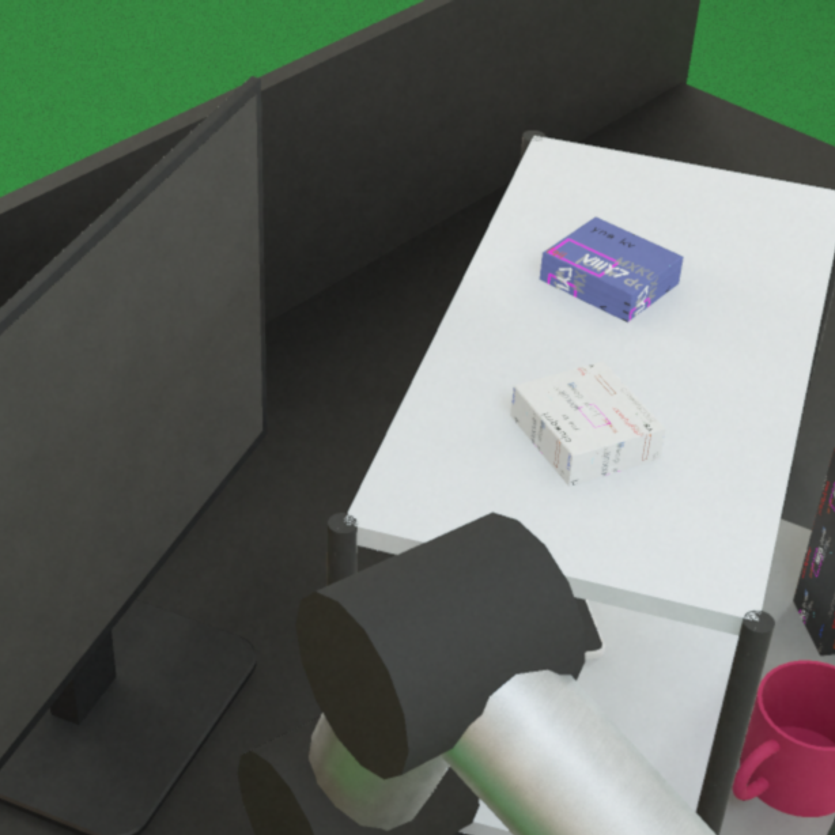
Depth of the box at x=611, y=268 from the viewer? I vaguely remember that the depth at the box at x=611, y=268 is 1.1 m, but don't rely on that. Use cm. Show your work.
True size ≈ 8.8 cm
Endpoints: (558, 242), (664, 294)
Size in the image = sqrt((664 - 558)^2 + (294 - 242)^2) = 118 px
Focal length ≈ 1700 px
Distance from the camera = focal length * true size / size in the image = 1700 * 8.8 / 118 = 126.8 cm
